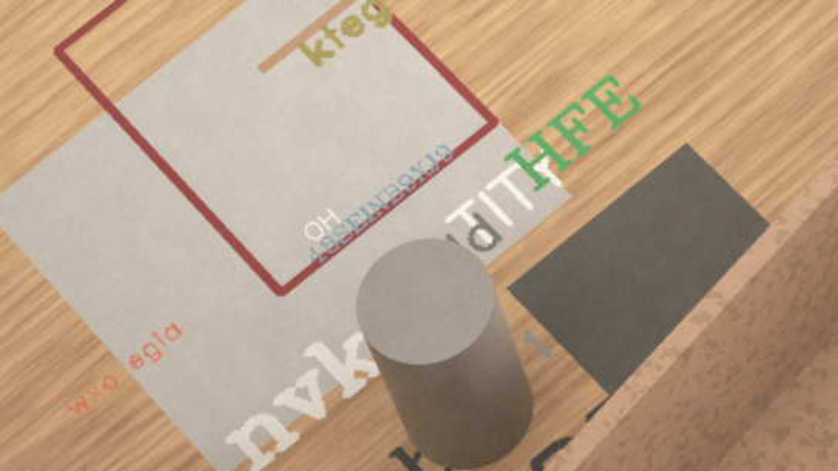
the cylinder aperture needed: 35 mm.
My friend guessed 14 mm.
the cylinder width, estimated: 35 mm.
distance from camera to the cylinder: 936 mm.
